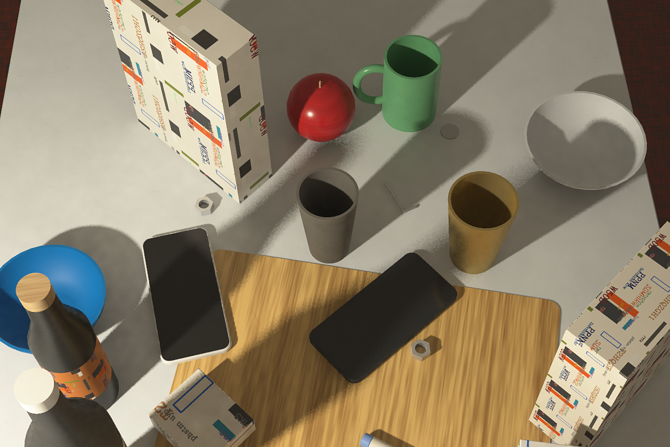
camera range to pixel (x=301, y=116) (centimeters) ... 119.9
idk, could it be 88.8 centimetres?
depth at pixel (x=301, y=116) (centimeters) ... 119.9
